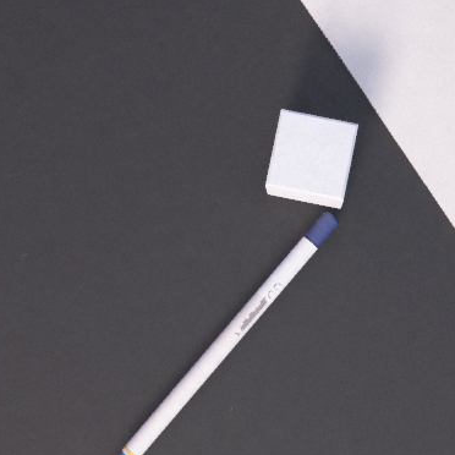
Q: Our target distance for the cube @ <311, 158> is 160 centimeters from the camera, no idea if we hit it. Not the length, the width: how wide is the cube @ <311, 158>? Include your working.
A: Depth ≈ 38.1 cm
Edges: (273, 151), (349, 166)
Size in the image = √((349 - 273)² + (166 - 151)²) = 77 px
Focal length ≈ 1070 px
Real size = depth × size in the image / focal length = 38.1 × 77 / 1070 = 2.7 cm
